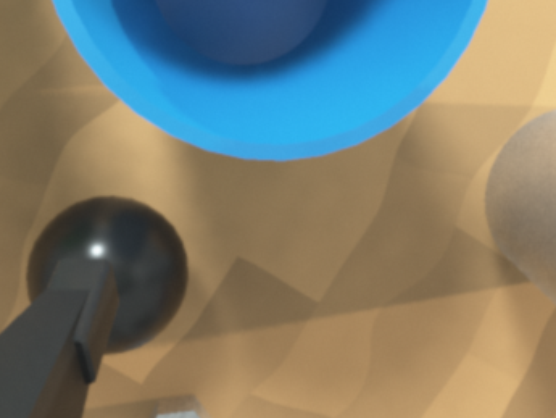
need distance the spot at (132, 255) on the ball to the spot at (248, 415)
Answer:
8.5 centimeters.
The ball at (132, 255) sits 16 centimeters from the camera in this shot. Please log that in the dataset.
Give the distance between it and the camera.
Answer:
16 centimeters.
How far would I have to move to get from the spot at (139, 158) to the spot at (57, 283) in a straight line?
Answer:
10.3 centimeters.
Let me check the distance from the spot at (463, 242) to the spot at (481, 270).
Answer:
1.2 centimeters.
